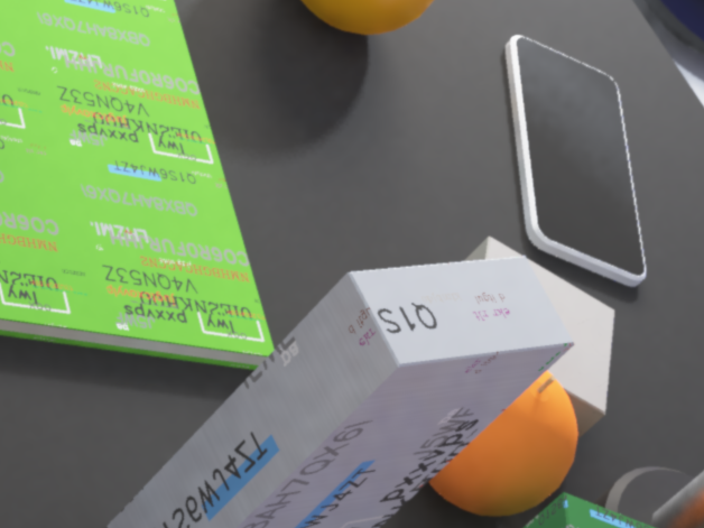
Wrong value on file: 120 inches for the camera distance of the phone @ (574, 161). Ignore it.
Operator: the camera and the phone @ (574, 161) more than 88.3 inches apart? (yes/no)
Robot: No.
